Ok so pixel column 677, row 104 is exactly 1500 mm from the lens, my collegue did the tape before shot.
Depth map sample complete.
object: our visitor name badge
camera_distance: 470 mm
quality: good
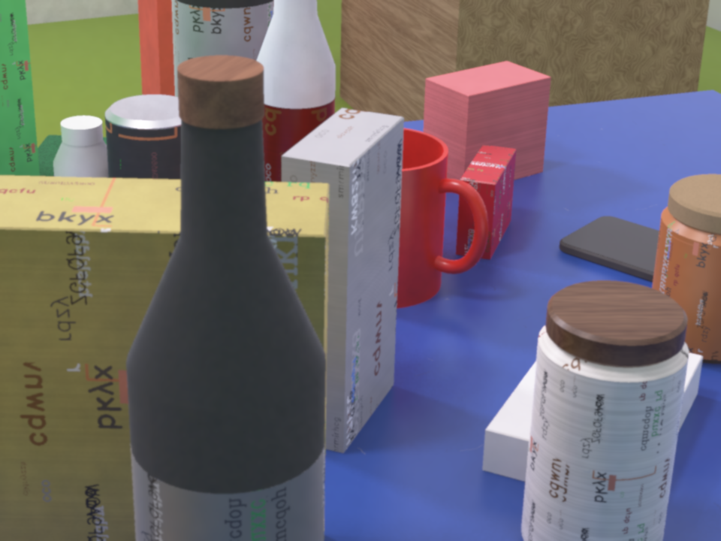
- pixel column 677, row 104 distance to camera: 1500 mm
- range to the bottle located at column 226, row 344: 526 mm
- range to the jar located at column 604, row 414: 703 mm
